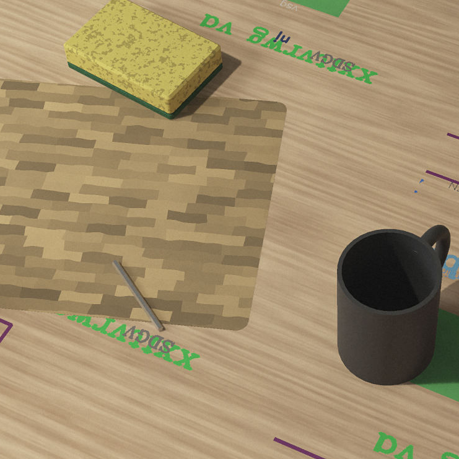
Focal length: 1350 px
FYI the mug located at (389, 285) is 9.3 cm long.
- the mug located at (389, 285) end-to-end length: 9.3 cm
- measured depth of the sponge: 91.1 cm
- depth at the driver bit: 82 cm
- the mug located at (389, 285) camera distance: 80.2 cm
